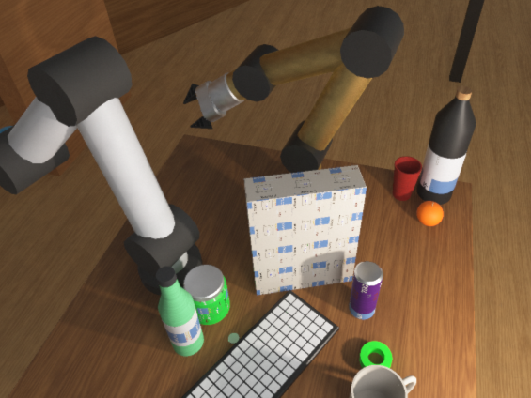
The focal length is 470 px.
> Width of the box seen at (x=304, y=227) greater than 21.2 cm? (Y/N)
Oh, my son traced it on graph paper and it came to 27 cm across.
Y
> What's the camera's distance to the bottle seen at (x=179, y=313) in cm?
~103.5 cm
